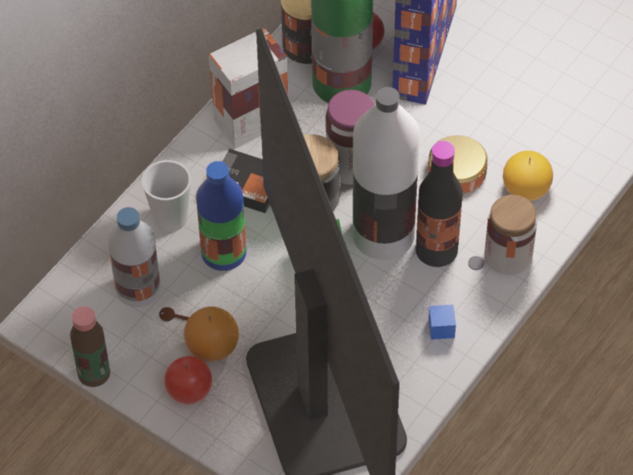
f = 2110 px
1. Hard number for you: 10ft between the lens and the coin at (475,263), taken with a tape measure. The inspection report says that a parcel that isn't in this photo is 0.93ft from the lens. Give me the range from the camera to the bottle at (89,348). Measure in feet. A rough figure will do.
approx. 9ft
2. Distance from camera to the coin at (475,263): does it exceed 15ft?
no
